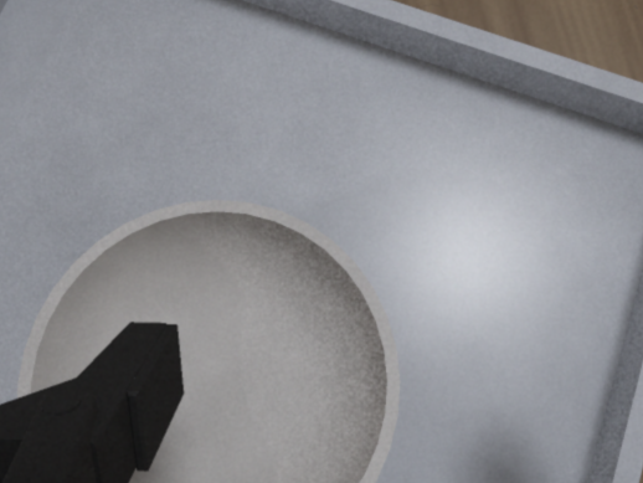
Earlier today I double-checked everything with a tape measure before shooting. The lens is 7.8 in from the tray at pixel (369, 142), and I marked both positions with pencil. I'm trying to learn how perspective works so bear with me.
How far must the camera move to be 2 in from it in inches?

5.8 in

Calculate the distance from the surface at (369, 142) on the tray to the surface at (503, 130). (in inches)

1.6 in

